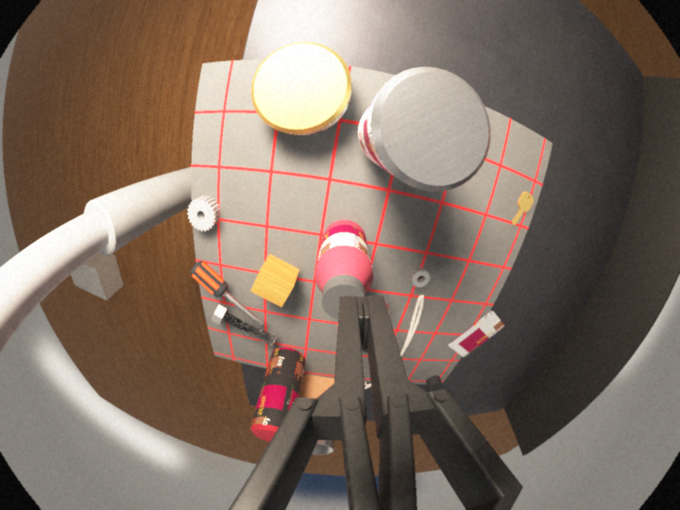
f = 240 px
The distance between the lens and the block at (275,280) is 24 cm.
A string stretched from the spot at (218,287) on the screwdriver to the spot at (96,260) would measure 169 cm.
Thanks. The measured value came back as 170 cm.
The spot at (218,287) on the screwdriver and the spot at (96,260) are 170 cm apart.
